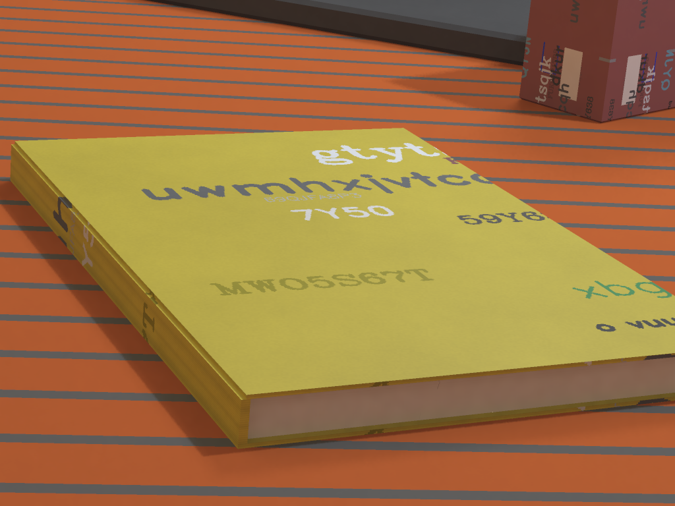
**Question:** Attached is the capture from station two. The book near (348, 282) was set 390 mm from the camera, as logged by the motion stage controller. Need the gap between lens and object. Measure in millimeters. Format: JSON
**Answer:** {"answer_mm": 390}

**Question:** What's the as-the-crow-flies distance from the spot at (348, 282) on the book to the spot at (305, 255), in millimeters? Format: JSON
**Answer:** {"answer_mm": 18}

